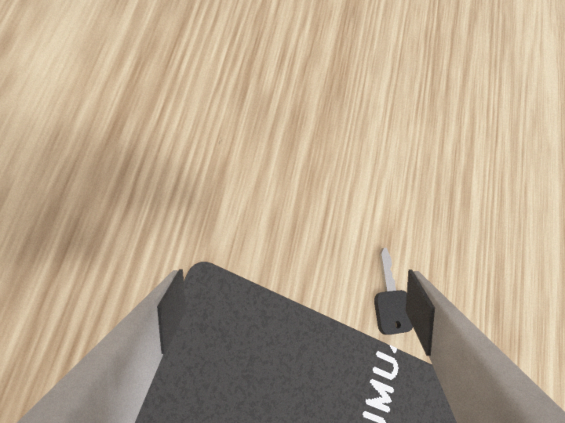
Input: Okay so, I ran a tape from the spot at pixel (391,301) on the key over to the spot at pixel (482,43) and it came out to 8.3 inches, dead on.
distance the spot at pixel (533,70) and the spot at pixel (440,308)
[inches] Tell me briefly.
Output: Straight line: 12.2 inches.
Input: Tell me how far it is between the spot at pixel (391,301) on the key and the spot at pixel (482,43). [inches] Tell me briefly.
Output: Straight line: 8.3 inches.
